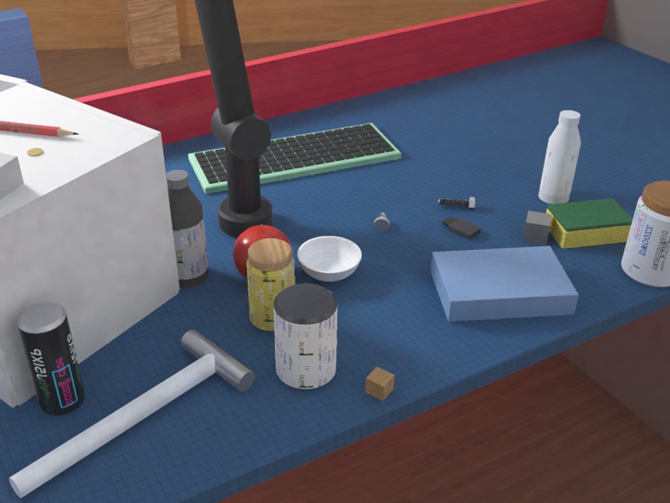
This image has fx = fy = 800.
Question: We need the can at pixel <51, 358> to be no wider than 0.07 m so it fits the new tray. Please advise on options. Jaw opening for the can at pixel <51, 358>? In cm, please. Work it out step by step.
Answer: Depth ≈ 89.1 cm
Endpoints: (28, 364), (74, 352)
Size in the image = √((74 − 28)² + (364 − 352)²) = 48 px
Physical size = depth × size in the image / focal length = 89.1 × 48 / 800 = 5.3 cm
